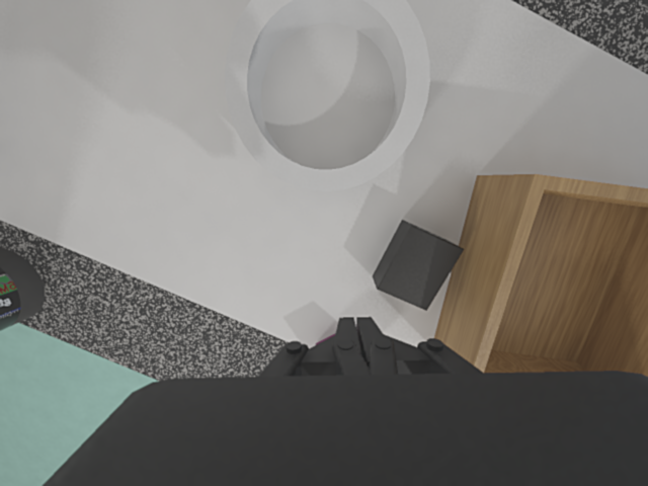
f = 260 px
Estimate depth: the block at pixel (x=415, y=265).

5.7 inches from the camera.

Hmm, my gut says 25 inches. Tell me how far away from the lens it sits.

About 5.7 inches.

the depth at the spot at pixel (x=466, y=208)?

That's 6.2 inches.

